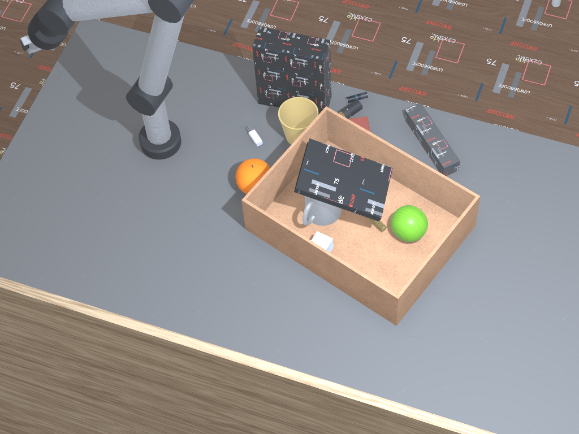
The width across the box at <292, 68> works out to 0.17 metres.
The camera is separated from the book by 2.73 metres.
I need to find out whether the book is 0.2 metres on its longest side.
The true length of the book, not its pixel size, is 0.19 metres.
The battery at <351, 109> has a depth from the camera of 2.96 metres.
